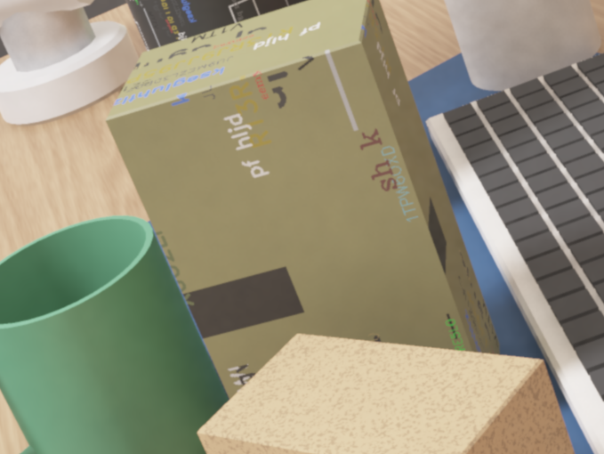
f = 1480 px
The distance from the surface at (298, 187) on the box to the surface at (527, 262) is 0.15 m.
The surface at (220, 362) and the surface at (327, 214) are 0.07 m apart.
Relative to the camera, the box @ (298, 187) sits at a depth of 0.51 m.
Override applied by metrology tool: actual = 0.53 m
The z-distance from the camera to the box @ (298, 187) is 0.53 m.
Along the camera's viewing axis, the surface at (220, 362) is 0.57 m out.
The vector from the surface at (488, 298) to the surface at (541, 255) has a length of 0.03 m.
